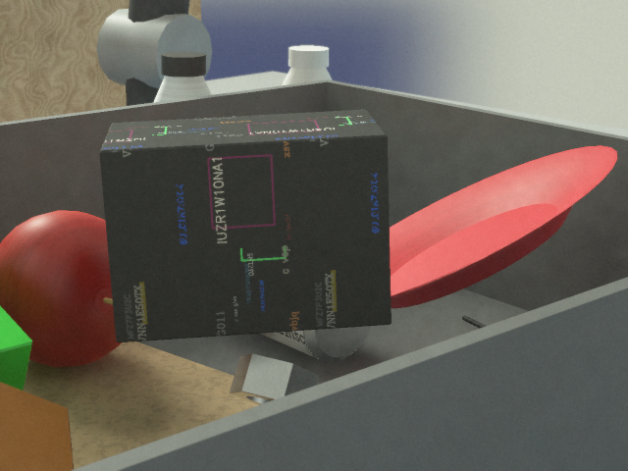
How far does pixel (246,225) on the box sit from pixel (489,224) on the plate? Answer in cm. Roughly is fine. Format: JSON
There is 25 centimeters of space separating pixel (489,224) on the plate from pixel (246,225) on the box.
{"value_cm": 25}
